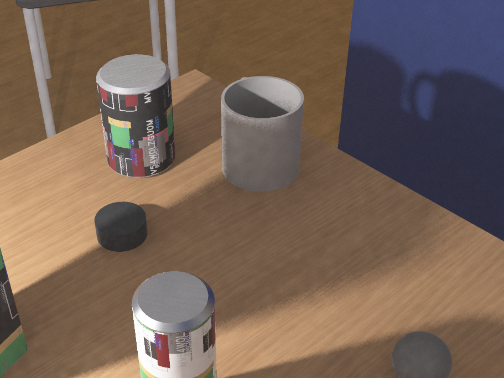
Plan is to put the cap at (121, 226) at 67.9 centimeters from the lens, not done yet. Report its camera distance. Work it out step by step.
Physical span ≈ 4.8 cm
Endpoints: (95, 230), (146, 223)
Apparent span = √((146 − 95)² + (230 − 223)²) = 51 px
Focal length ≈ 760 px
Depth = focal length × physical span ÷ apparent span = 760 × 4.8 ÷ 51 = 71.5 cm
